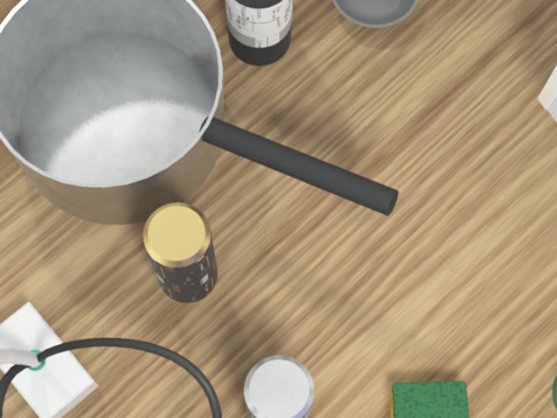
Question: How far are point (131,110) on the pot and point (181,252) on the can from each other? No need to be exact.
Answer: 22 centimetres

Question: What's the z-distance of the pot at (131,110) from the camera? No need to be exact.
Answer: 104 centimetres

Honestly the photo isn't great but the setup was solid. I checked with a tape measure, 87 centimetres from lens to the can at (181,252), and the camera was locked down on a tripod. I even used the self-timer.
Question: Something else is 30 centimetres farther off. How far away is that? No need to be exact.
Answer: 117 centimetres

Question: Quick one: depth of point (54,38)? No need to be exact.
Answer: 103 centimetres

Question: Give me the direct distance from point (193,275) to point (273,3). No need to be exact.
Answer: 24 centimetres

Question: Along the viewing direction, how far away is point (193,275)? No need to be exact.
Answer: 91 centimetres

